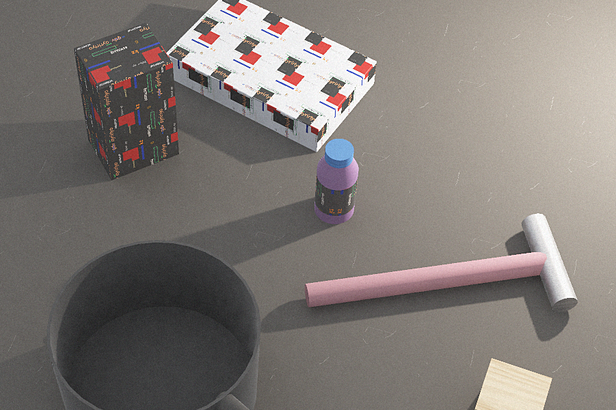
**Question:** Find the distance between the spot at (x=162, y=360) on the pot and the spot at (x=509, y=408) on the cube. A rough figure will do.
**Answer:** About 35 cm apart.

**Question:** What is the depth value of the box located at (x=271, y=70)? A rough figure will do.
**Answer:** Somewhere near 146 cm.

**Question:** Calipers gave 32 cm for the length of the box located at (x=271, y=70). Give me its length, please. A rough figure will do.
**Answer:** It's 32 cm long.

